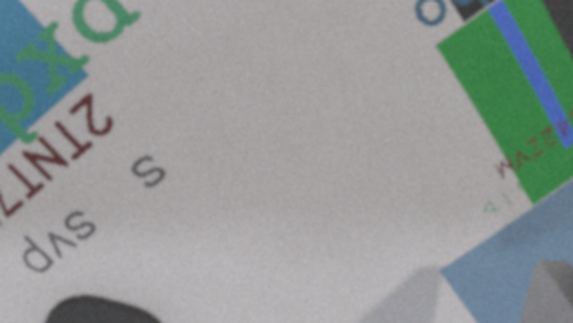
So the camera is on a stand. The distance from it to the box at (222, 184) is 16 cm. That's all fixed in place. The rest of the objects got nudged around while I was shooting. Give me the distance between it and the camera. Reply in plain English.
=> No need to estimate: it's 16 cm.
